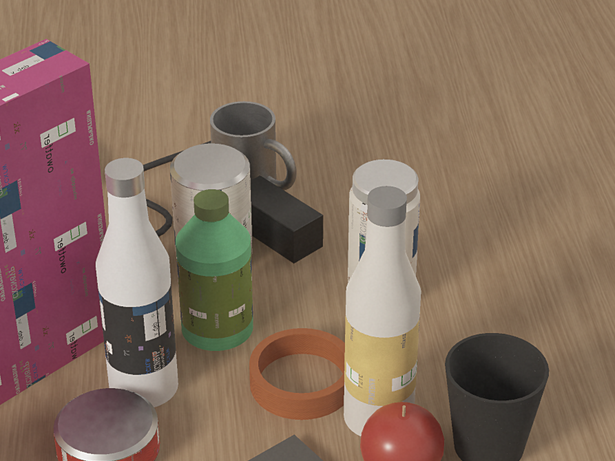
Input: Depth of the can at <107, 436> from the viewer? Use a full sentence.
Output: In camera coordinates, the can at <107, 436> has a depth of 121.6 centimetres.
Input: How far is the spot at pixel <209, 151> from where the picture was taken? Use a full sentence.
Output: The spot at pixel <209, 151> has a depth from the camera of 140.7 centimetres.
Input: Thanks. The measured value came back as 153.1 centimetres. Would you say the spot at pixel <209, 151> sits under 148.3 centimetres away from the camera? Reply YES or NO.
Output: NO
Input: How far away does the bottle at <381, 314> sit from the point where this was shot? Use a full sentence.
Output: The distance from the camera to the bottle at <381, 314> is 128 centimetres.
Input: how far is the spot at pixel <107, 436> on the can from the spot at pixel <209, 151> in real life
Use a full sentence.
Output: The direct distance between the spot at pixel <107, 436> on the can and the spot at pixel <209, 151> works out to 34.4 centimetres.
